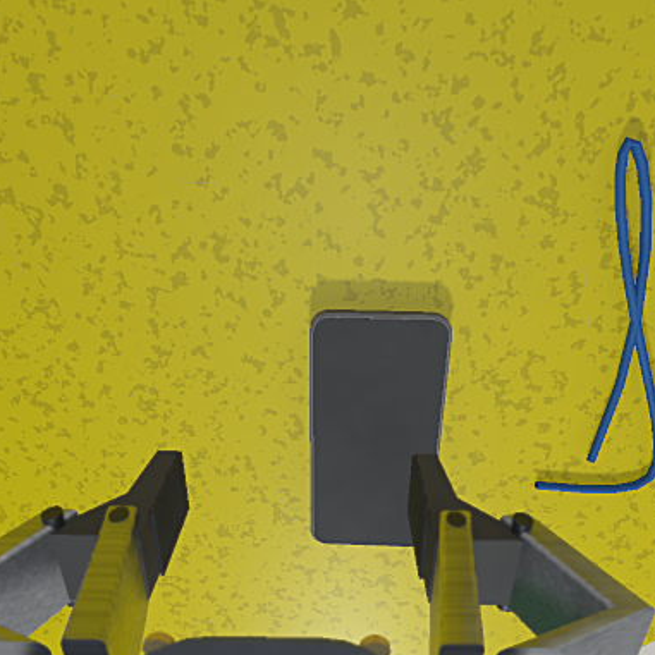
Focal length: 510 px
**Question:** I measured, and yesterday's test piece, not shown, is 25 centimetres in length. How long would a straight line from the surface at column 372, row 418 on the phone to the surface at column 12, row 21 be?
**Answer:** Approximately 23.7 centimetres.

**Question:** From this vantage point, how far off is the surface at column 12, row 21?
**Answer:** Approximately 21.6 centimetres.

